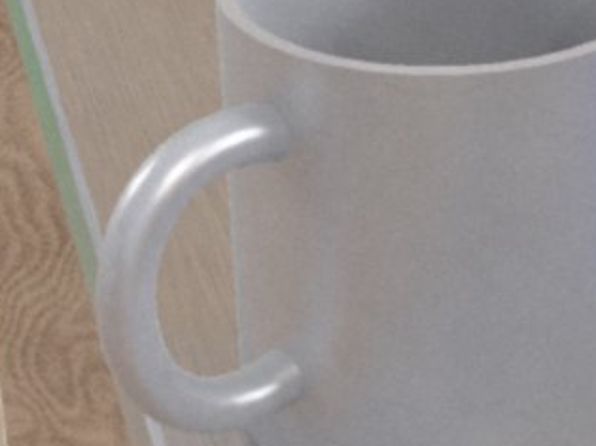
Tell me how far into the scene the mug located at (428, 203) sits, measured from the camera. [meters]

approx. 0.425 m

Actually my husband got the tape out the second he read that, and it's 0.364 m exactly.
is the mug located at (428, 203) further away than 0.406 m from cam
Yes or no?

no

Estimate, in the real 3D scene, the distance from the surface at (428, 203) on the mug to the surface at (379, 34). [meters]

approx. 0.065 m

